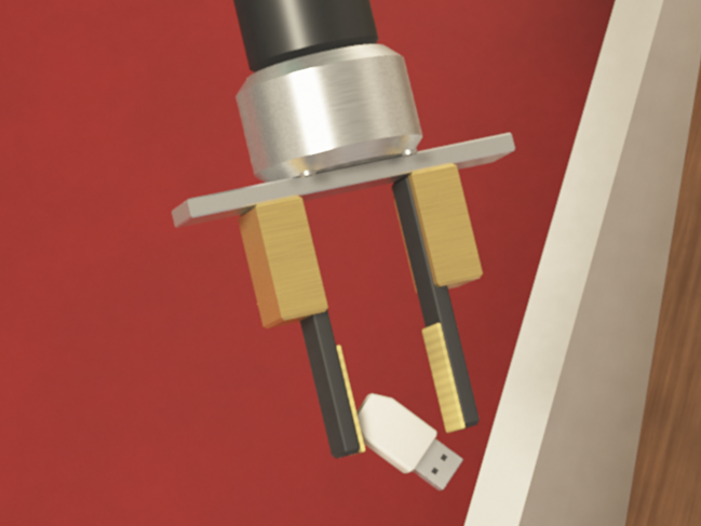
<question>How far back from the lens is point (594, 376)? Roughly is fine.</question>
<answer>63 in.</answer>
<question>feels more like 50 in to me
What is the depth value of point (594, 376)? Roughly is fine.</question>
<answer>Looks like 63 in.</answer>
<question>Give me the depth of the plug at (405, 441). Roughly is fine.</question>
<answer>That's 42 in.</answer>
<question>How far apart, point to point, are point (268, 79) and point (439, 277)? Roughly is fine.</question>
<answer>Close to 3 in.</answer>
